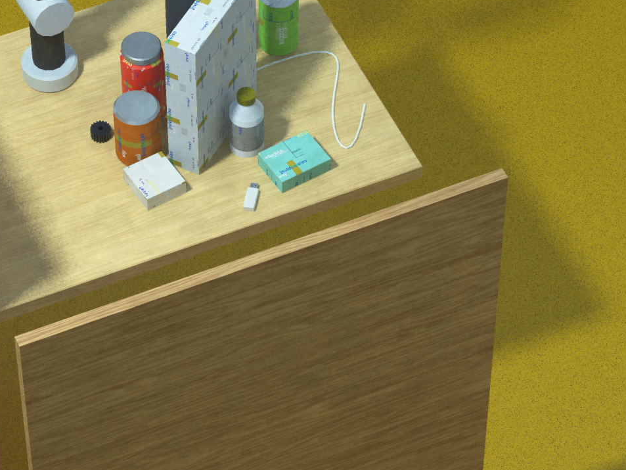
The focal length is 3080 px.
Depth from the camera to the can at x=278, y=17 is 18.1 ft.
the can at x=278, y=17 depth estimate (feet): 18.1
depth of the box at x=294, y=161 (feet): 17.7
